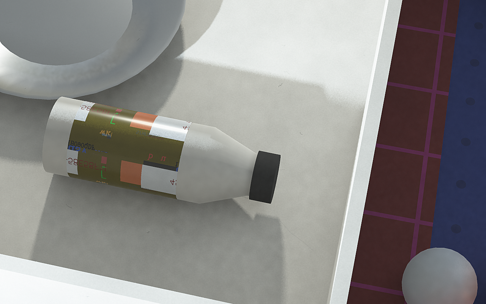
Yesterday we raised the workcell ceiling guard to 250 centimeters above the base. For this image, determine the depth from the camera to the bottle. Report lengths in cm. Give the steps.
Actual size ≈ 13.9 cm
Edge pixels: (44, 132), (276, 179)
Size in pixels = √((276 − 44)² + (179 − 132)²) = 237 px
Focal length ≈ 1080 px
Distance = focal length × actual size / size in pixels = 1080 × 13.9 / 237 = 63.3 cm
